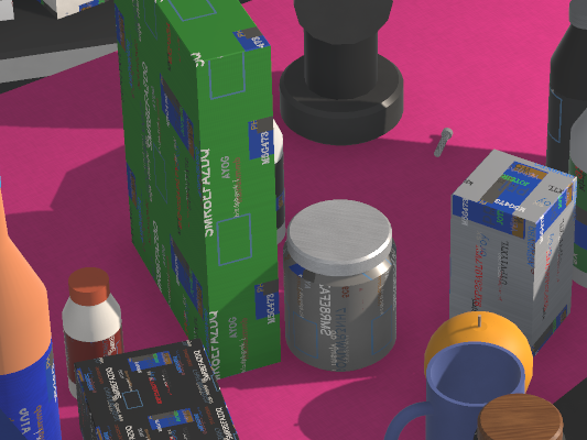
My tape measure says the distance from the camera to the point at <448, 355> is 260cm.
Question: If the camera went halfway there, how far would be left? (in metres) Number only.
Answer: 1.3

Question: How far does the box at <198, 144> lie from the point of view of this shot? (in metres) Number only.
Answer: 2.6

